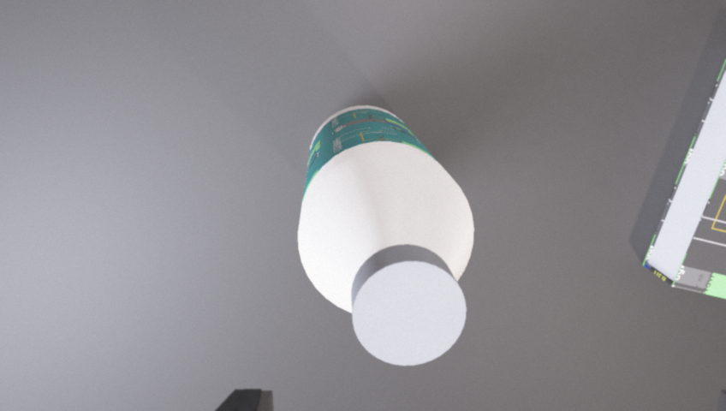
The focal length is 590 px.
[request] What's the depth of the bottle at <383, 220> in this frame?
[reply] 17.9 centimeters
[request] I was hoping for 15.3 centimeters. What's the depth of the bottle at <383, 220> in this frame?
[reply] 17.9 centimeters
